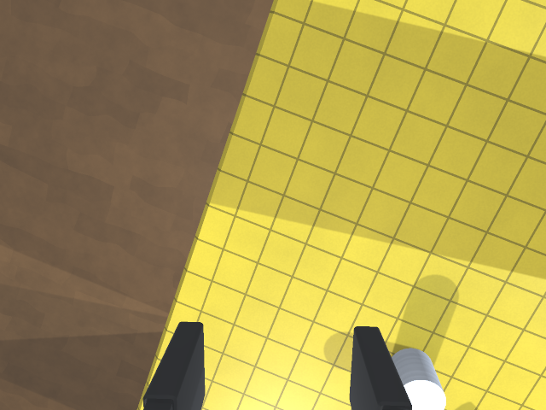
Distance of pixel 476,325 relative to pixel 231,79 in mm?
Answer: 978
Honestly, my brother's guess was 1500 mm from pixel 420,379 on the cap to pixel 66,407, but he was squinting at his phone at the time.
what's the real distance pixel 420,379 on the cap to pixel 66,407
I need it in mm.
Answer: 1528
